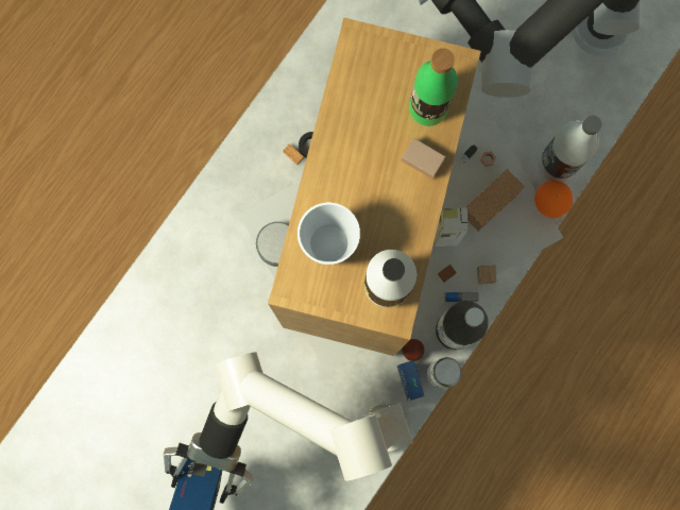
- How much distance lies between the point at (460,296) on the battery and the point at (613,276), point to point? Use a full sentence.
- The Euclidean distance from the point at (460,296) on the battery to the point at (613,276) measures 2.6 ft.
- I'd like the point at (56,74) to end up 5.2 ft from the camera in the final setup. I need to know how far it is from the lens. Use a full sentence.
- The point at (56,74) sits 9.3 ft from the camera.
